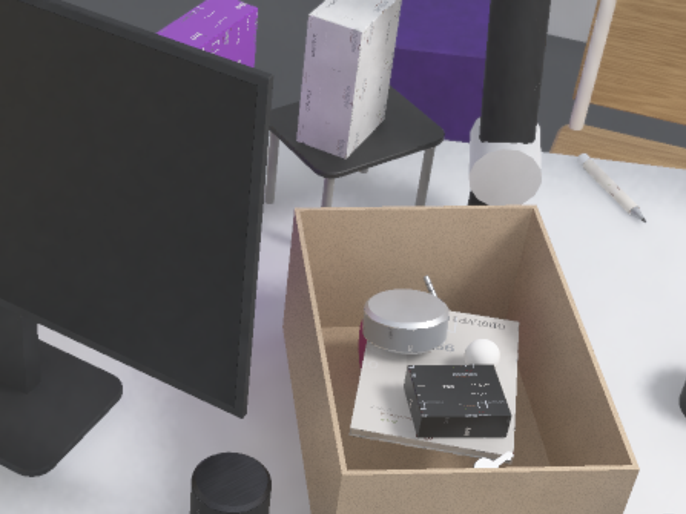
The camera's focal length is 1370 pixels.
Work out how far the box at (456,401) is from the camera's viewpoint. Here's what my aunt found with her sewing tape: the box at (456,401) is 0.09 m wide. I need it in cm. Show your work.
Actual span = 9.0 cm (as stated)
Edge pixels: (408, 401), (507, 401)
Apparent span = 507 - 408 = 99 px
Depth = focal length * actual span / apparent span = 1370 * 9.0 / 99 = 124.5 cm
